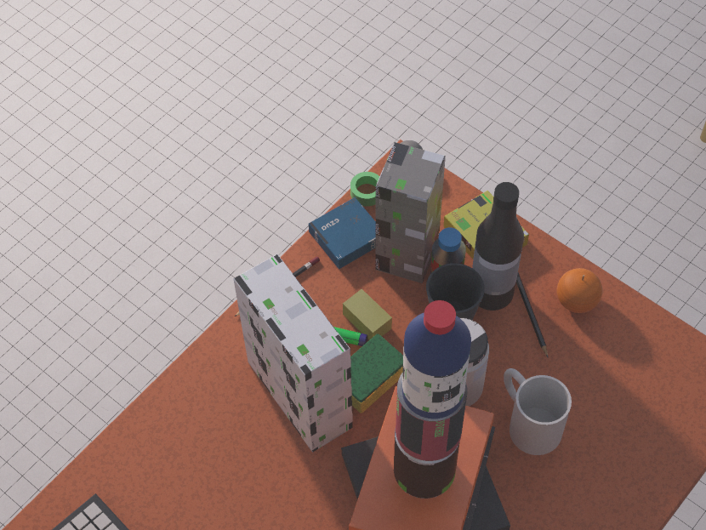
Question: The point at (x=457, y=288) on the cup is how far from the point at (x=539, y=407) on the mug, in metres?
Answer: 0.19 m

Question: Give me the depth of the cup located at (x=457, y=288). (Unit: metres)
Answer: 1.71 m

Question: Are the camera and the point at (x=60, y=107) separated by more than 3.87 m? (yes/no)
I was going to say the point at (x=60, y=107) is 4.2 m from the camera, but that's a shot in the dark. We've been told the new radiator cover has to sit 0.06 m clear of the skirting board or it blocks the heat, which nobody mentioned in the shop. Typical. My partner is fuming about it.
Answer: No

